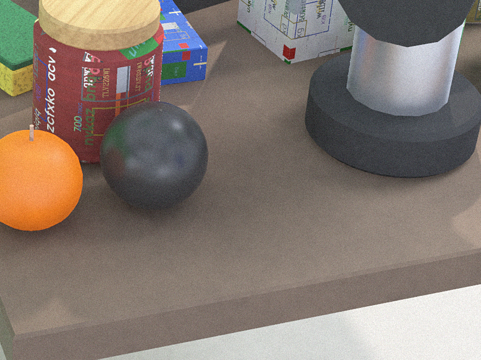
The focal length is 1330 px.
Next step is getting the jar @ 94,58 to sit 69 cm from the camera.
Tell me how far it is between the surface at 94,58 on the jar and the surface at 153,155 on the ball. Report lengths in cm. roughly 7.7 cm
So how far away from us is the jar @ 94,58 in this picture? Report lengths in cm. Depth: 81.8 cm.
